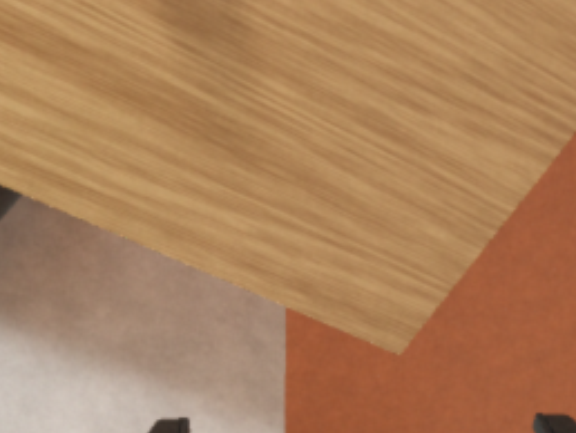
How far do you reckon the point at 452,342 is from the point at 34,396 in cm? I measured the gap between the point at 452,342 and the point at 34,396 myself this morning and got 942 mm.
94.2 cm
